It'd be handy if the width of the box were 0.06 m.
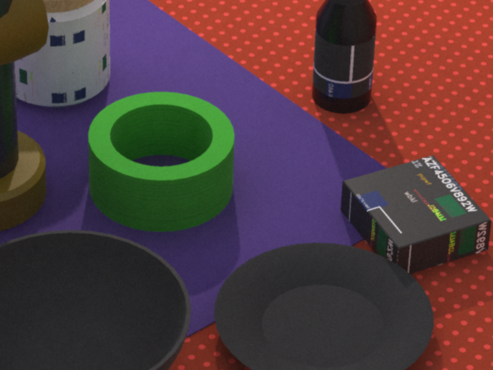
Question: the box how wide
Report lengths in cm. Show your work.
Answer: Depth ≈ 158.6 cm
Edges: (358, 232), (471, 198)
Size in pixels = sqrt((471 - 358)^2 + (232 - 198)^2) = 118 px
Focal length ≈ 2180 px
True size = depth * size in pixels / focal length = 158.6 * 118 / 2180 = 8.6 cm
